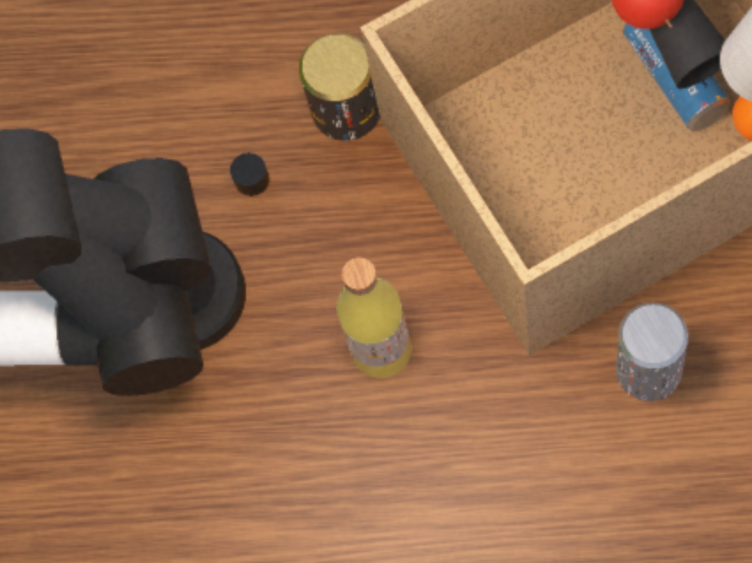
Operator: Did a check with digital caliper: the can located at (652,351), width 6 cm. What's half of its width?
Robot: 3 cm.
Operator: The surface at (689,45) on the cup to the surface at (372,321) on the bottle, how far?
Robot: 40 cm.
